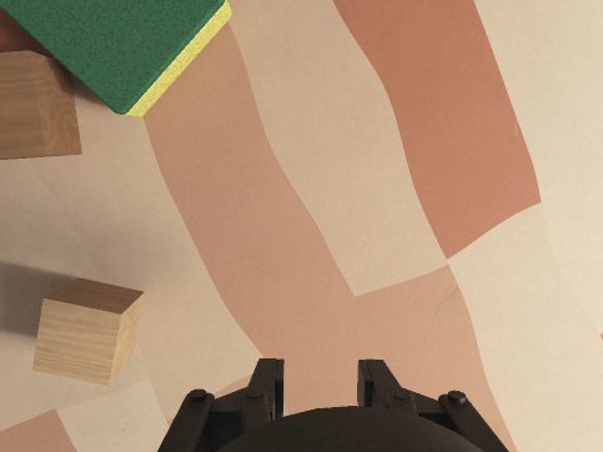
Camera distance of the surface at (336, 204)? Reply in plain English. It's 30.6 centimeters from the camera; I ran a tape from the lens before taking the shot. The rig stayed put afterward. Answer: 30.6 centimeters, going by the figure you gave.
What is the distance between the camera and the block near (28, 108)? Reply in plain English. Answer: That's 24.9 centimeters.
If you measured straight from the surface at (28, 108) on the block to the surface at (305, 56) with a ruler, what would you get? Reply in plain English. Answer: 15.6 centimeters
